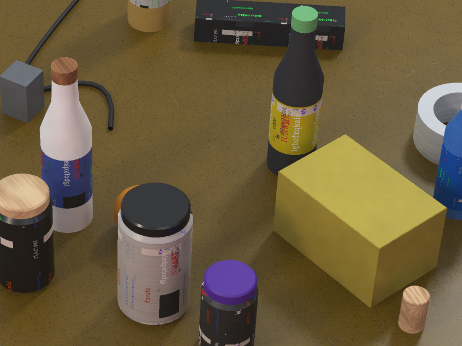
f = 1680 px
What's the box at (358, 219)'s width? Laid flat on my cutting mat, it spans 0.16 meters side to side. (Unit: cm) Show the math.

Real span ≈ 16.0 cm (given)
No estimate is needed, so the answer is 16.0 cm.
